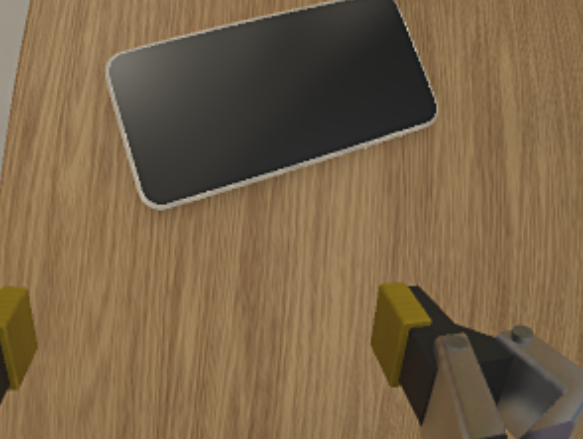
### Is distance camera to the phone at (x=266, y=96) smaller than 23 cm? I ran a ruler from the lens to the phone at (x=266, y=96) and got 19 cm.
yes

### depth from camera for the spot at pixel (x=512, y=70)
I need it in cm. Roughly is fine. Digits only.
23

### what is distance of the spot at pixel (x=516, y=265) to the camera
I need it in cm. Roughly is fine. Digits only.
22

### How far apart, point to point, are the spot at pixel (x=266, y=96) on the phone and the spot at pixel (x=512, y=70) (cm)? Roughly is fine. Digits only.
12

